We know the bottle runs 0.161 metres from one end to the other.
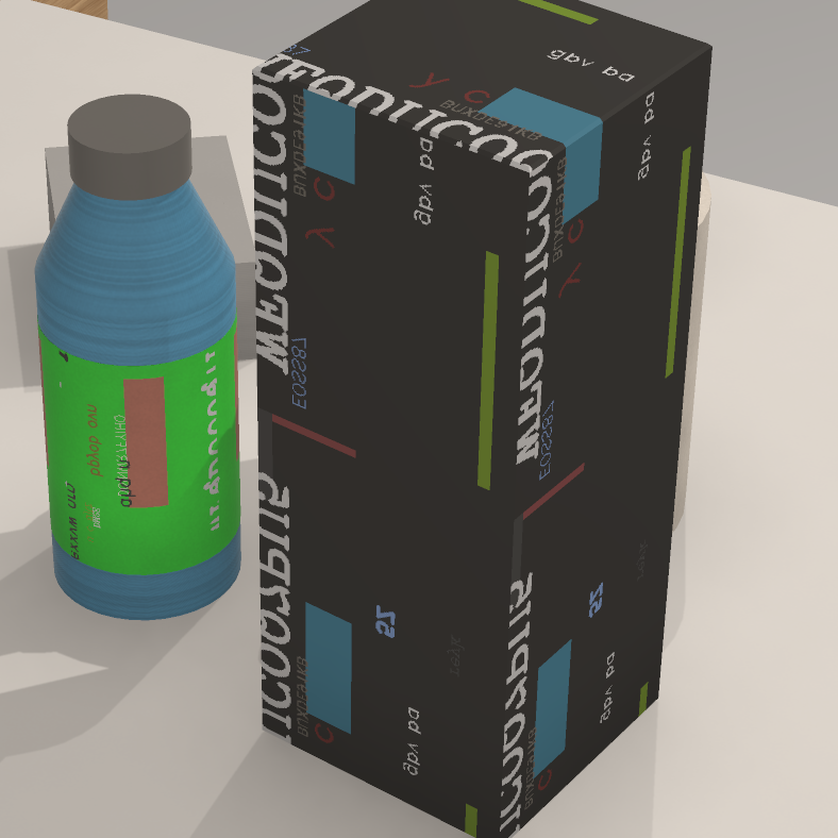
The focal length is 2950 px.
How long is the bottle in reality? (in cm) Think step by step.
Physical size ≈ 16.1 cm (given)
No estimate is needed, so the answer is 16.1 cm.
